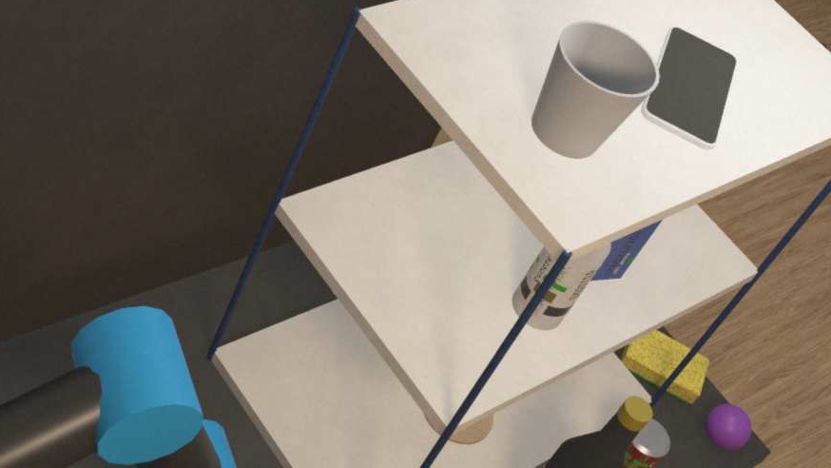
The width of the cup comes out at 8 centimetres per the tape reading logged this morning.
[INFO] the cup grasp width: 8 centimetres.
